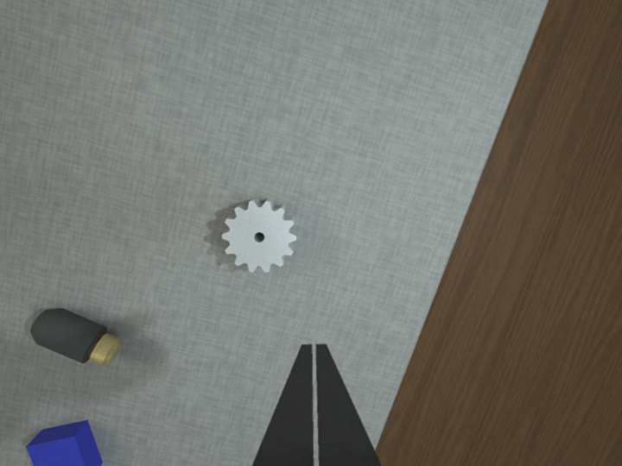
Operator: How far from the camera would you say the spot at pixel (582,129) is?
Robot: The spot at pixel (582,129) sits about 105.3 cm away.
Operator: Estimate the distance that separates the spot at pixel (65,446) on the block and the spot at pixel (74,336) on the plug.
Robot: The distance is about 8.4 cm.
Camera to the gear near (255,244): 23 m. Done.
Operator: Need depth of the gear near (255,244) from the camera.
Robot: 23 m can't be right. It looks like about 22.6 cm.
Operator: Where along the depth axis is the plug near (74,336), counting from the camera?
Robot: About 23 cm.
